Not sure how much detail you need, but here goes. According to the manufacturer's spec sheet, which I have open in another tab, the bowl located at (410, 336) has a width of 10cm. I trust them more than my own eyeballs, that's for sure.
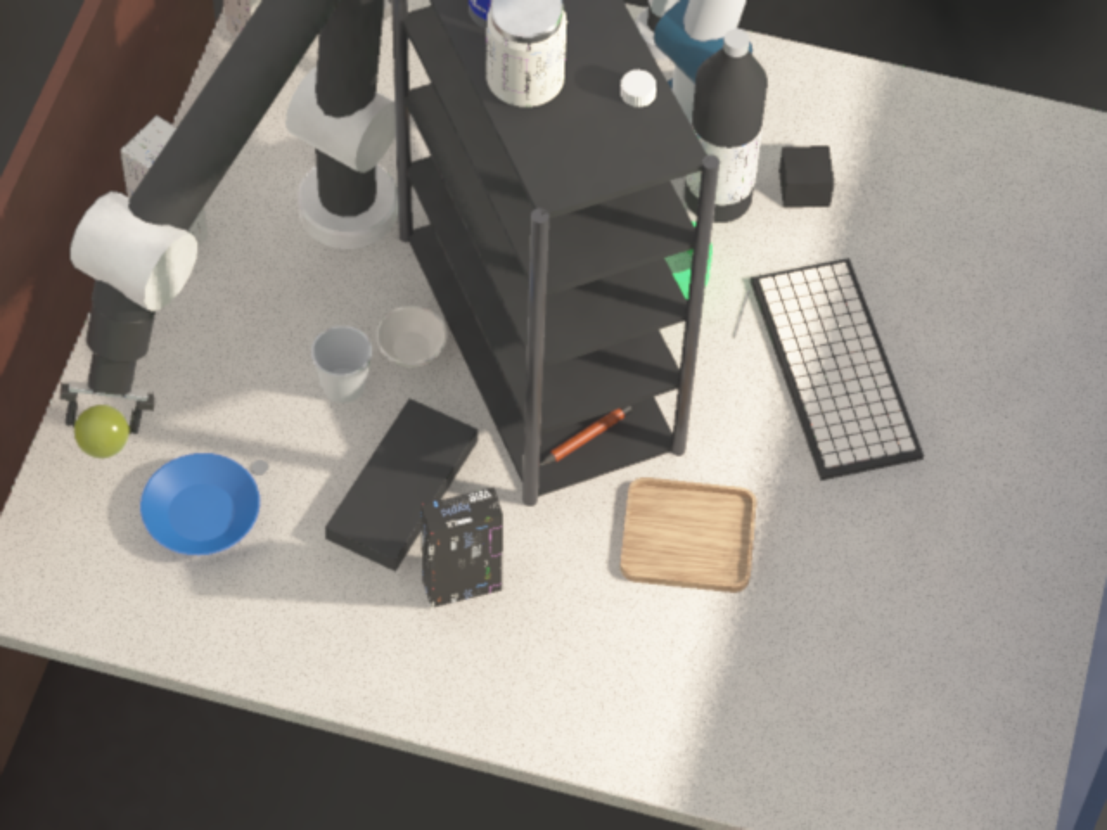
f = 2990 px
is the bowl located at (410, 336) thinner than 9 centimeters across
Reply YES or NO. NO
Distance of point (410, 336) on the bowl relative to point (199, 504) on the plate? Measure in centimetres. 41 centimeters
